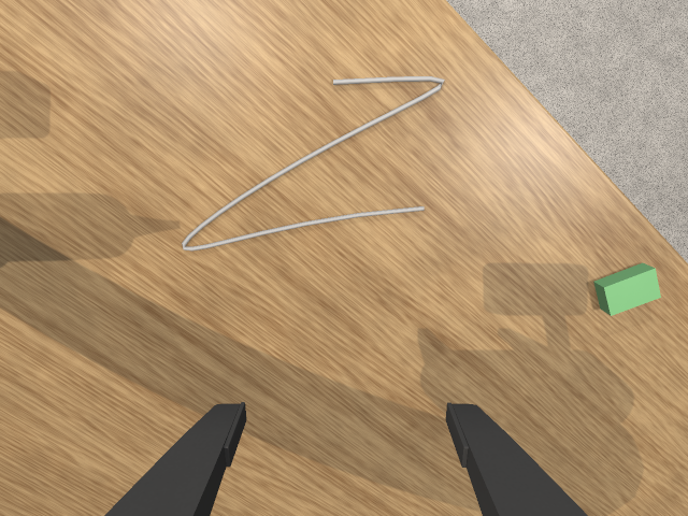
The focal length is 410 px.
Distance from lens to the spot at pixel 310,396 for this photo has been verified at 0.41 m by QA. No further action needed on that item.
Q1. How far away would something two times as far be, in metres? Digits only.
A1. 0.82

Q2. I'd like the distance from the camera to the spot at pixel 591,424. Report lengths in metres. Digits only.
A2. 0.43

